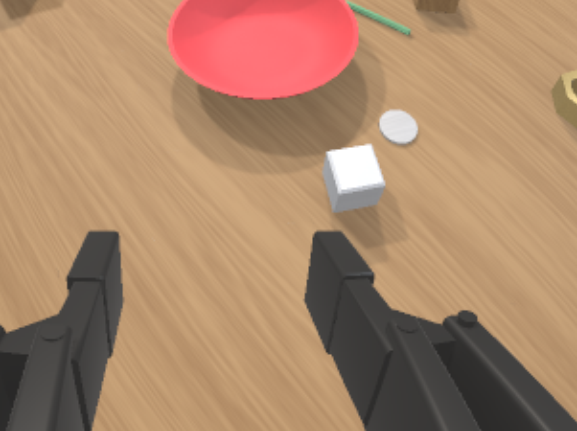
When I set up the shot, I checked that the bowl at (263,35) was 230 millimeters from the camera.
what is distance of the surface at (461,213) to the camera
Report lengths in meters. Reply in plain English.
0.194 meters.
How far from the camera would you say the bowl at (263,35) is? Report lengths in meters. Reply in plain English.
The camera is 0.23 meters from the bowl at (263,35).
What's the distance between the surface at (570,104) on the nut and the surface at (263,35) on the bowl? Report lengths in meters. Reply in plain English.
Straight line: 0.177 meters.
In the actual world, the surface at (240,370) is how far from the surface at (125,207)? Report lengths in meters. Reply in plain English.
I get 0.088 meters.
